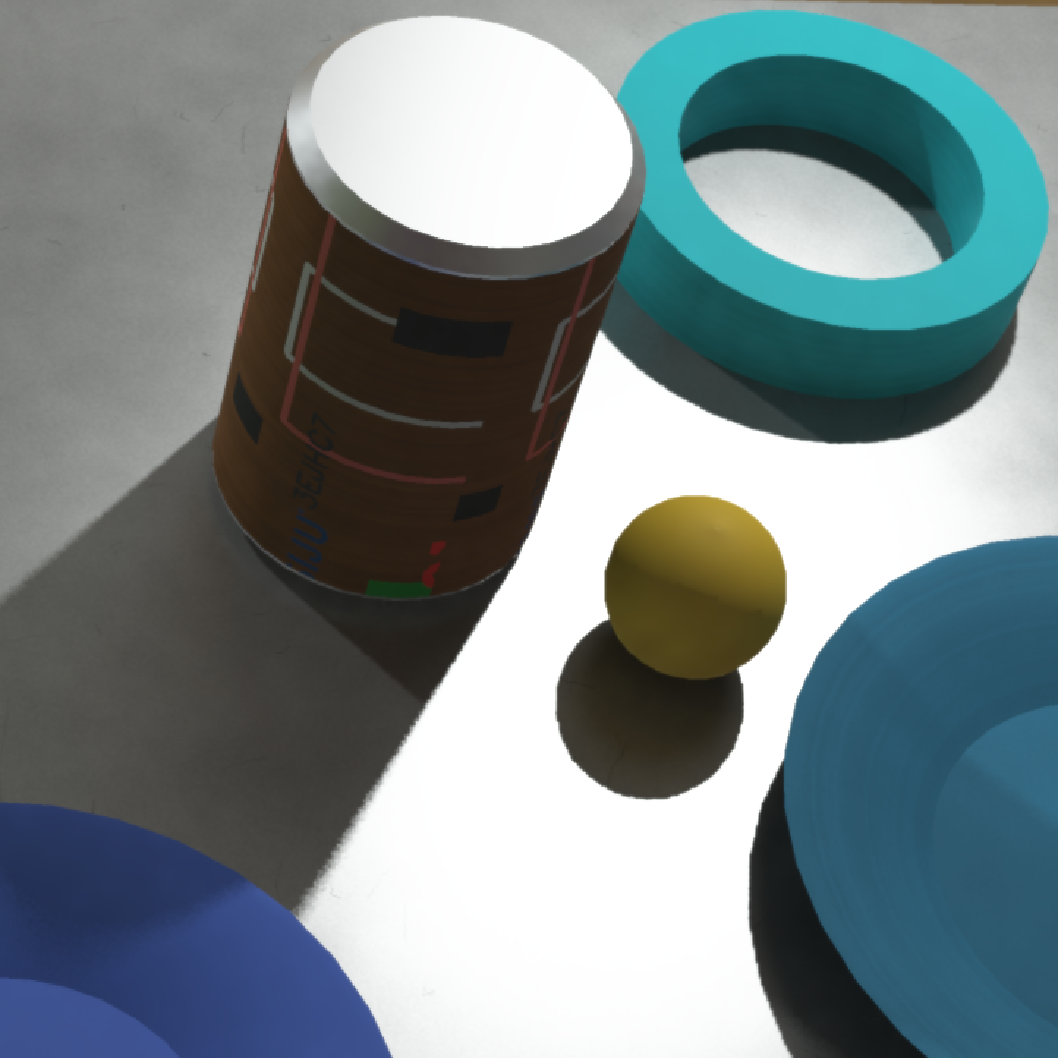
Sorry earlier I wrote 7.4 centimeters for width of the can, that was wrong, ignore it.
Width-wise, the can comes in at 7.2 centimeters.
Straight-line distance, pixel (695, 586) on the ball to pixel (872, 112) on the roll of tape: 19.2 centimeters.
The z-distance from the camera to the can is 72.1 centimeters.
